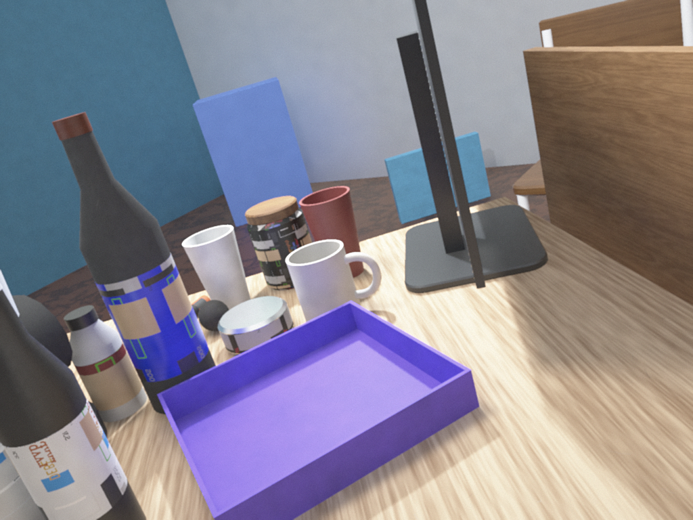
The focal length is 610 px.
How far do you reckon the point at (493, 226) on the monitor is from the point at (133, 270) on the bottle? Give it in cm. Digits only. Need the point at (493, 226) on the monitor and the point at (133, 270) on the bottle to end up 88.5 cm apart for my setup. 47.8
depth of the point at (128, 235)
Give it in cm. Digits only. 56.4
